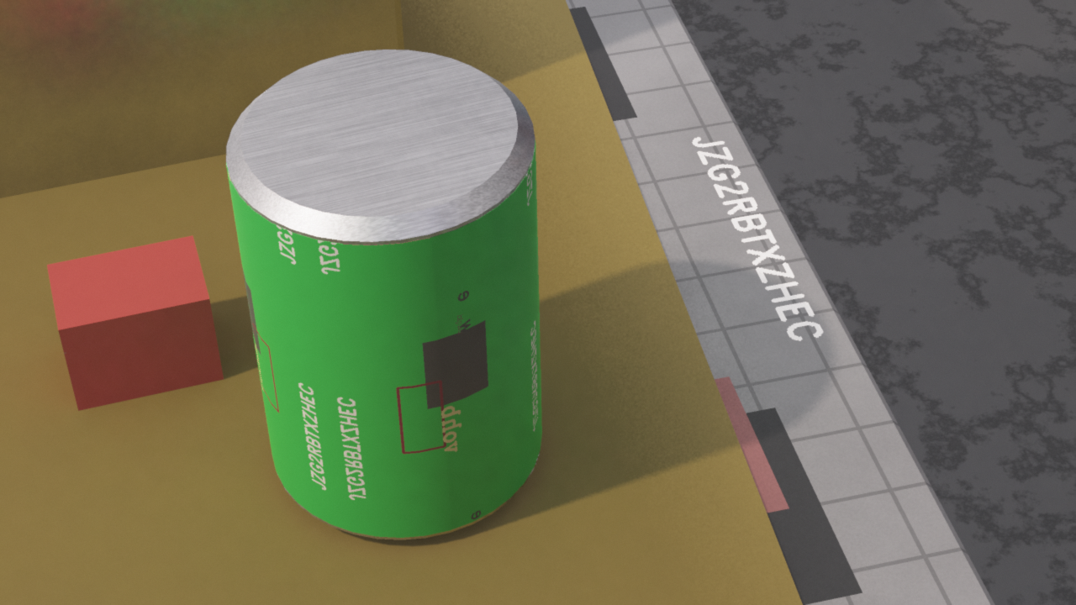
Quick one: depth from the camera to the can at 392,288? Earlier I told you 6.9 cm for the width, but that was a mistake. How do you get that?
True size ≈ 7.2 cm
Edge pixels: (251, 317), (538, 271)
Apparent size = √((538 - 251)² + (317 - 271)²) = 291 px
Focal length ≈ 1930 px
Depth = focal length · true size / apparent size = 1930 · 7.2 / 291 = 47.8 cm
